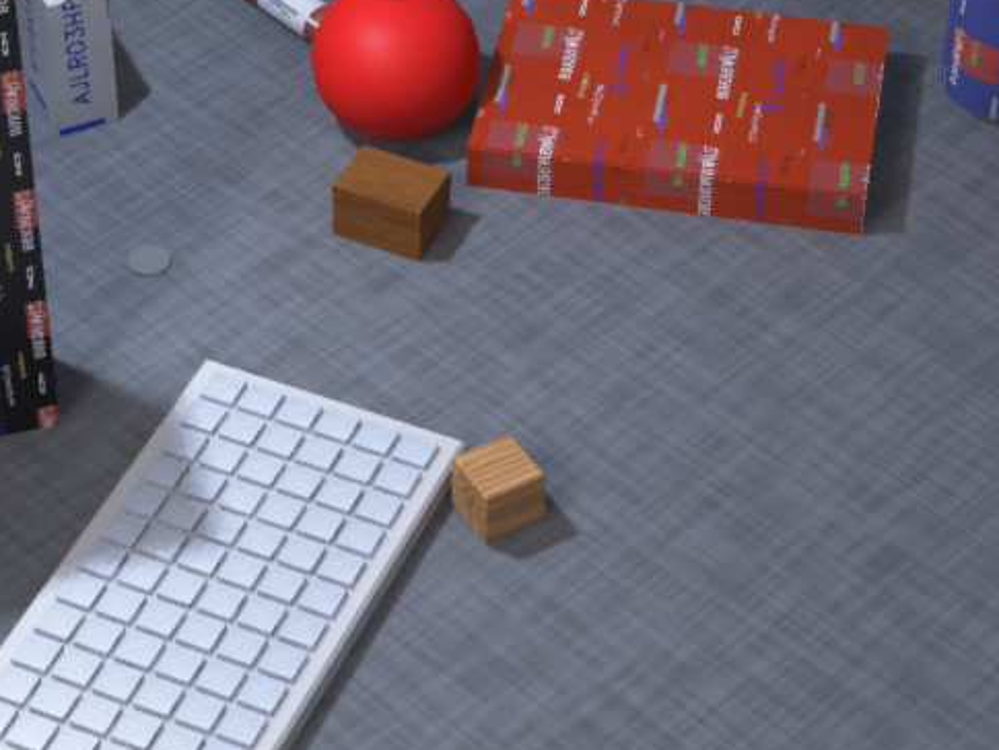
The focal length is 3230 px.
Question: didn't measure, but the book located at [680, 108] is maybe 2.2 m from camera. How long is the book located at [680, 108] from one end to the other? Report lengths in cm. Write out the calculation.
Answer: Distance: about 158.9 cm
Edges: (486, 82), (874, 131)
Apparent span = sqrt((874 - 486)^2 + (131 - 82)^2) = 391 px
True span = distance * apparent span / focal length = 158.9 * 391 / 3230 = 19.2 cm
